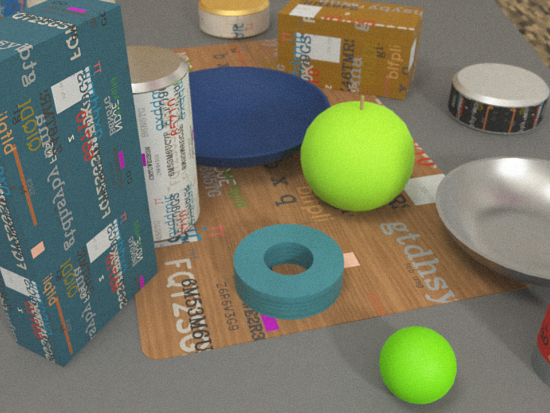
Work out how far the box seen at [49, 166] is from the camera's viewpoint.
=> 30 cm
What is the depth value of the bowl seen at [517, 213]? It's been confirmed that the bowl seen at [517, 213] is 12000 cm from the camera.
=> That 12000 cm doesn't fit this picture. I'd estimate 46.7 cm.
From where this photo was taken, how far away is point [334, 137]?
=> 43.2 cm
